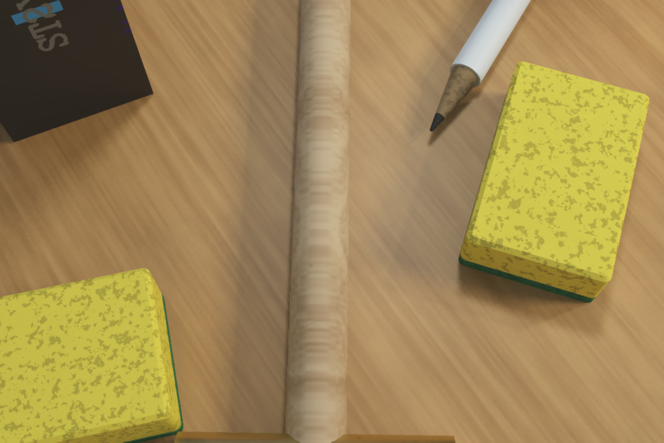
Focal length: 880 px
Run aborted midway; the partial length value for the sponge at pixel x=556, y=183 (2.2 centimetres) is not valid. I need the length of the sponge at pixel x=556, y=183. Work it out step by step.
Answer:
Distance from the camera ~ 39.5 cm
Edges: (529, 285), (589, 79)
Size in pixels = sqrt((589 - 529)**2 + (285 - 79)**2) = 215 px
Real size = distance from the camera * size in pixels / focal length = 39.5 * 215 / 880 = 9.7 cm
